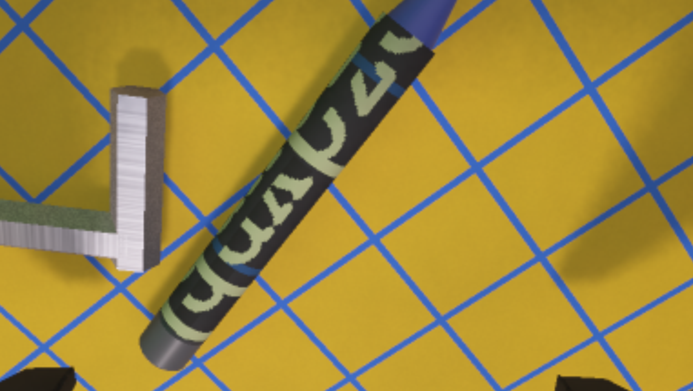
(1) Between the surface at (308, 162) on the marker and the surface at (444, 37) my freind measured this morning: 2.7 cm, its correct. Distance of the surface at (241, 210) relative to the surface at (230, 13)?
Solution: It comes to 2.8 cm.
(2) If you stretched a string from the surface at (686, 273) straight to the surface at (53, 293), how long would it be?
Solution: Straight line: 10.8 cm.
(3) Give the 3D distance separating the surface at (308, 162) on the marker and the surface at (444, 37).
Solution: It's 2.7 cm.
